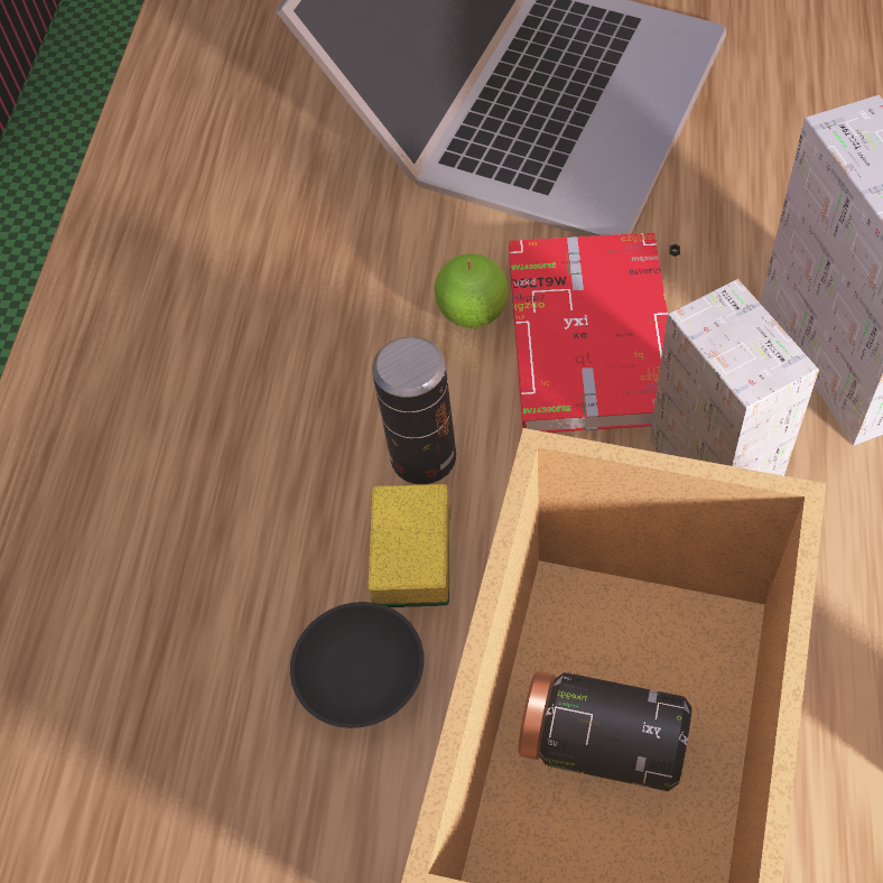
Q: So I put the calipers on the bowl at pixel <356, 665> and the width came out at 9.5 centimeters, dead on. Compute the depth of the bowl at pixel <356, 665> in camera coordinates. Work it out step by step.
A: Physical size ≈ 9.5 cm (your figure)
Endpoints: (290, 665), (423, 665)
Apparent size = 423 - 290 = 133 px
Focal length ≈ 1220 px
Distance from the camera = focal length × physical size / apparent size = 1220 × 9.5 / 133 = 87.1 cm
